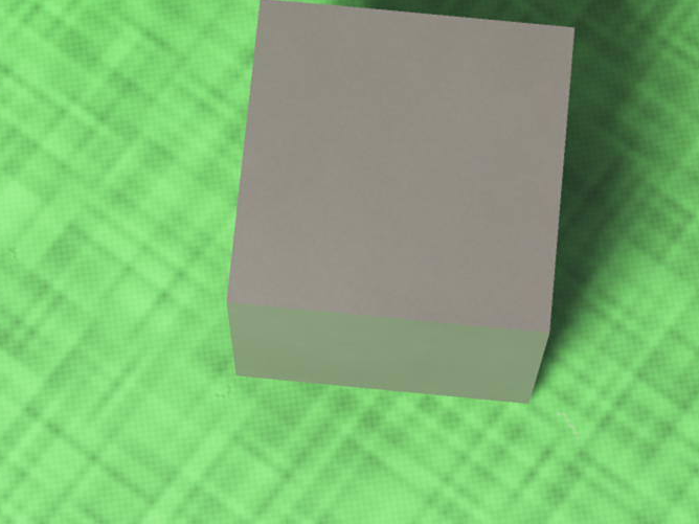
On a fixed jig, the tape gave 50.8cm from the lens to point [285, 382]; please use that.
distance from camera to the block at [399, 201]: 46.5cm
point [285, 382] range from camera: 50.8cm
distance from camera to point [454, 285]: 46.1cm
